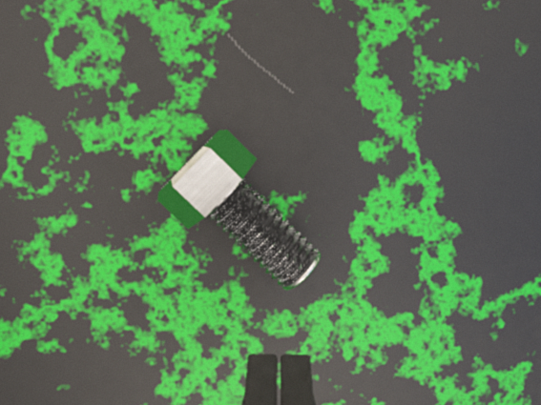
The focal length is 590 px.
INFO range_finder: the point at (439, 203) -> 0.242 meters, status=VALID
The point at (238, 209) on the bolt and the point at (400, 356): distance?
0.097 meters
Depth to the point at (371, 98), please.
0.234 meters
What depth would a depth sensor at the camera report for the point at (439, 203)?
0.242 meters
